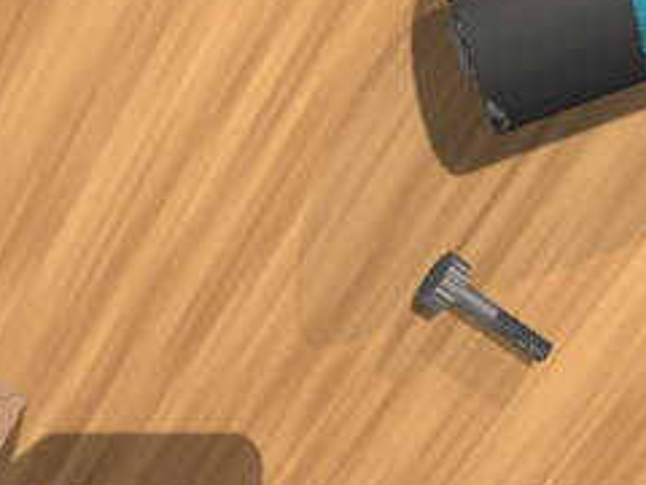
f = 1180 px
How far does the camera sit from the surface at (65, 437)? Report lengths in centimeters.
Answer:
The surface at (65, 437) sits about 20.9 cm away.
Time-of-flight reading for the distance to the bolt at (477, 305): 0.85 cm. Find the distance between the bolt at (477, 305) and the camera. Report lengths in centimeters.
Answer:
That 0.85 cm doesn't fit this picture. I'd estimate 19 cm.
